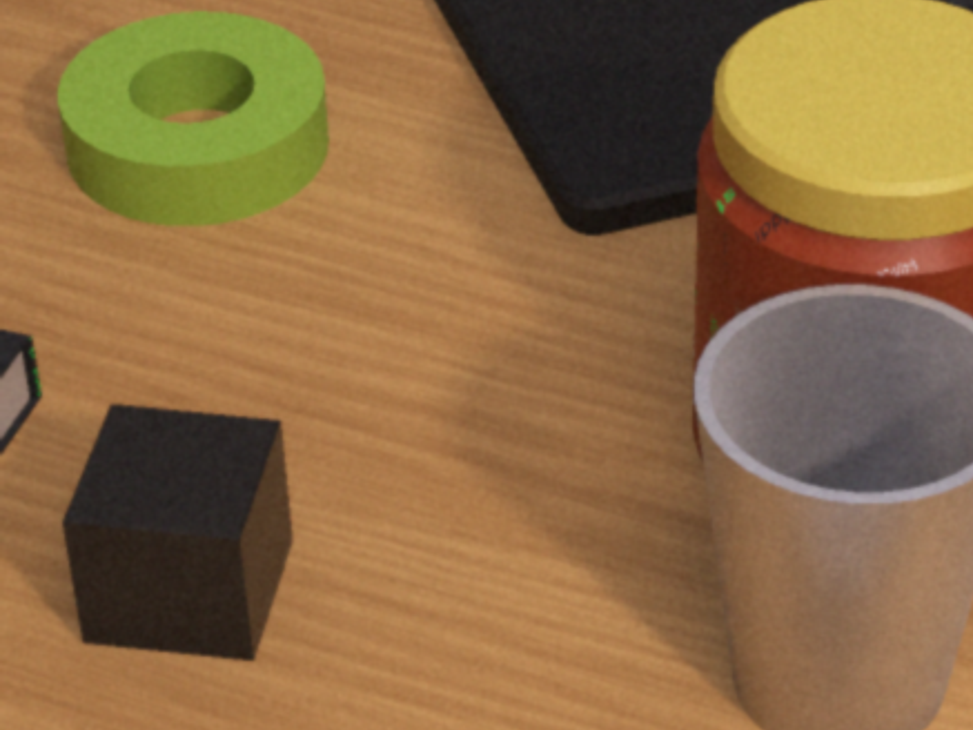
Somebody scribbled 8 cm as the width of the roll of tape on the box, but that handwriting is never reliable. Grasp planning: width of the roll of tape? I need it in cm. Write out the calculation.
Depth ≈ 77.3 cm
Edge pixels: (63, 131), (327, 105)
Apparent span = sqrt((327 - 63)^2 + (131 - 105)^2) = 265 px
Focal length ≈ 3060 px
Actual span = depth * apparent span / focal length = 77.3 * 265 / 3060 = 6.7 cm
